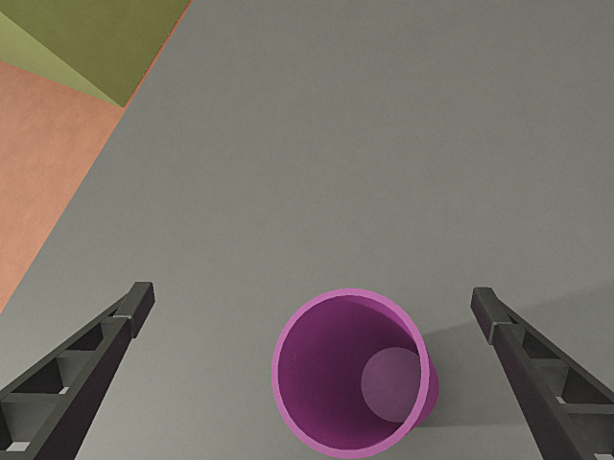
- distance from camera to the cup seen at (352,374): 28.2 cm.
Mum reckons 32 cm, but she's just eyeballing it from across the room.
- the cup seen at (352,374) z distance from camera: 28.2 cm.
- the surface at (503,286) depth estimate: 28.4 cm.
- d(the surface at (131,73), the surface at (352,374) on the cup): 139.6 cm.
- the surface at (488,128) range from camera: 31.9 cm.
